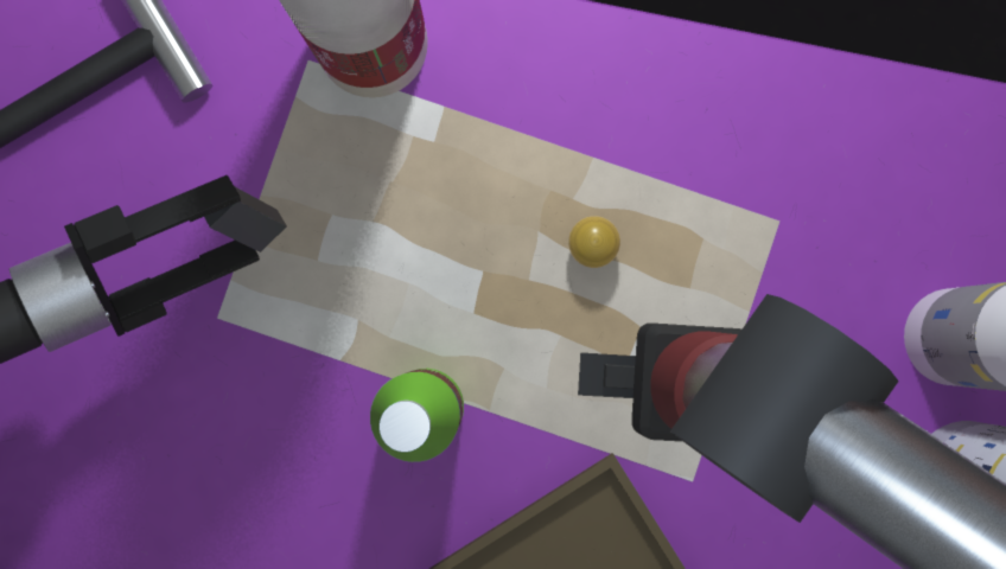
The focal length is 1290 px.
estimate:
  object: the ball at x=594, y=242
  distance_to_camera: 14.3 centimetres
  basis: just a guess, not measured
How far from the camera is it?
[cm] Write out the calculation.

Real span ~ 3.9 cm
Edges: (568, 241), (619, 241)
Span in pixels = 619 - 568 = 51 px
Depth = focal length * real span / span in pixels = 1290 * 3.9 / 51 = 98.6 cm
